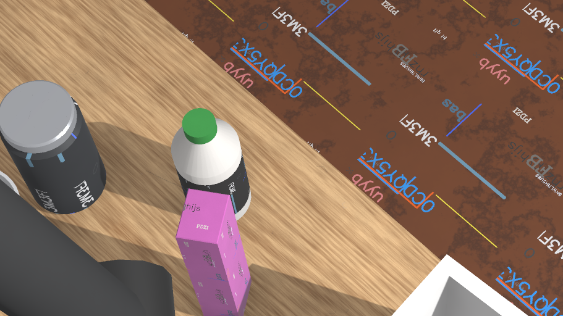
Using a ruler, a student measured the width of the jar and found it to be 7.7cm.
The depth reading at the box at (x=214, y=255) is 120.9cm.
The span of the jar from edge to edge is 7.7cm.
